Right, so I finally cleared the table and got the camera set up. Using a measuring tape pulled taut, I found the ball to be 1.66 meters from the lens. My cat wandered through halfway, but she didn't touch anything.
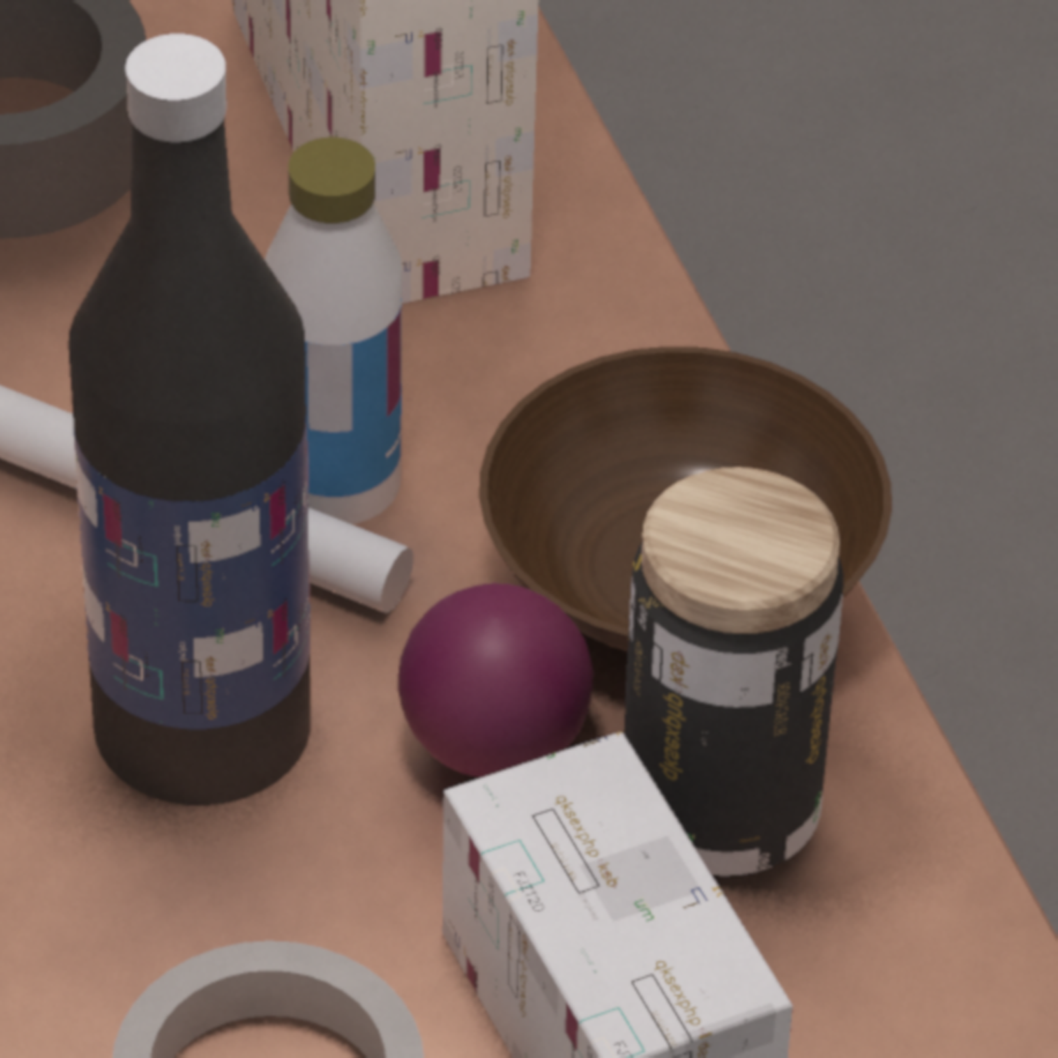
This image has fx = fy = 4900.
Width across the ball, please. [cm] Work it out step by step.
Depth ≈ 166.0 cm (from the question)
Endpoints: (403, 706), (585, 645)
Apparent span = √((585 − 403)² + (706 − 645)²) = 192 px
True span = depth × apparent span / focal length = 166.0 × 192 / 4900 = 6.5 cm
